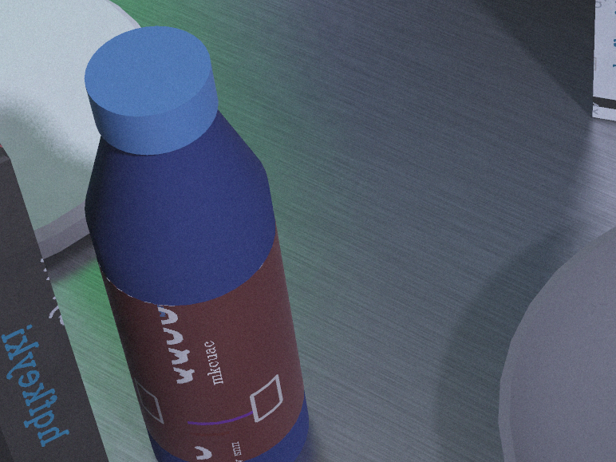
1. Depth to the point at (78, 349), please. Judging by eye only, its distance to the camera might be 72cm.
56.9cm
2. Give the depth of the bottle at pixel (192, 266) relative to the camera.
45.3cm
